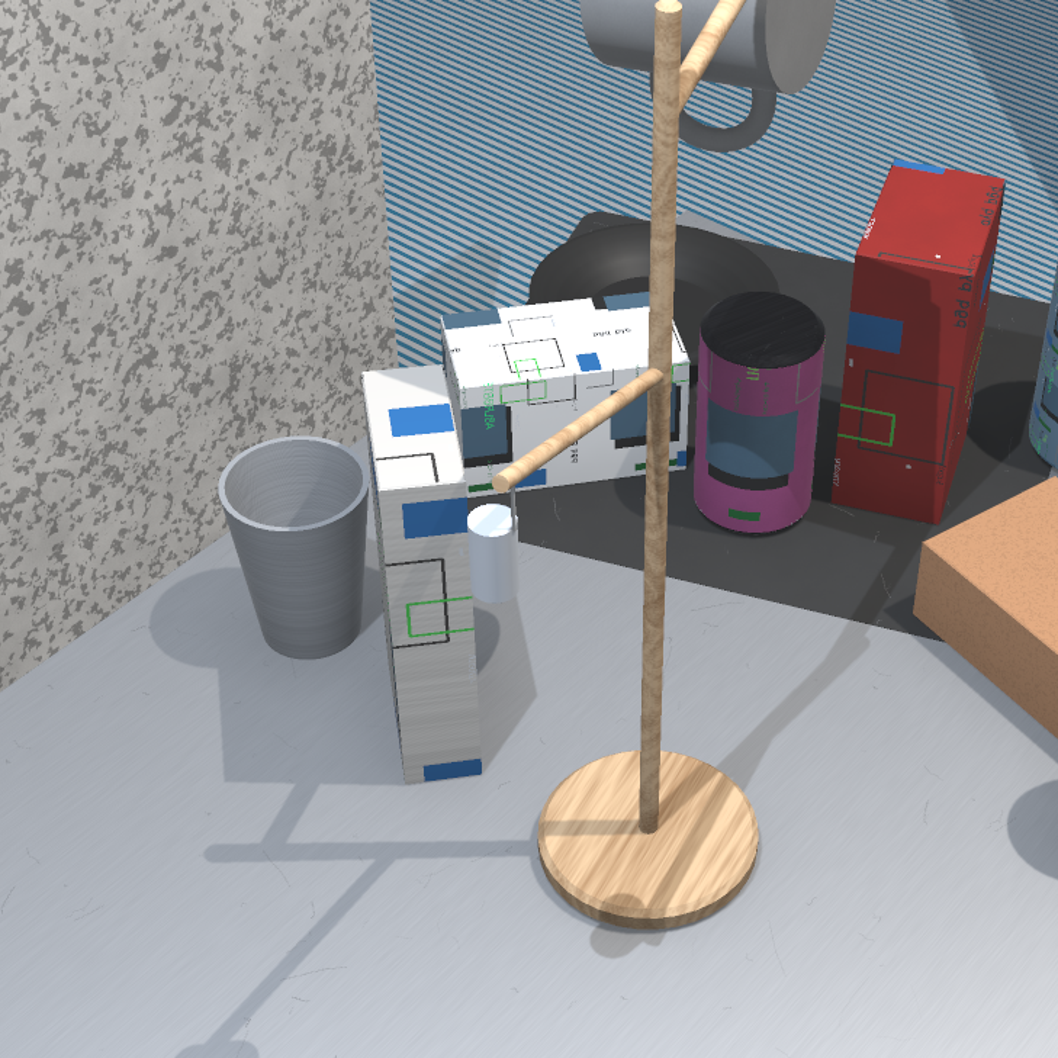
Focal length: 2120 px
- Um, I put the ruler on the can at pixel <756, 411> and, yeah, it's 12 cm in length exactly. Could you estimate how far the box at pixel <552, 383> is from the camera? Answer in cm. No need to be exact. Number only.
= 103
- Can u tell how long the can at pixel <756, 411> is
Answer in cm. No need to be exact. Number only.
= 12
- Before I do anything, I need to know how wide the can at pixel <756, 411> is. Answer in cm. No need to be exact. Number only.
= 6
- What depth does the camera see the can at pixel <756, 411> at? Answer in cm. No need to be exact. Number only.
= 100
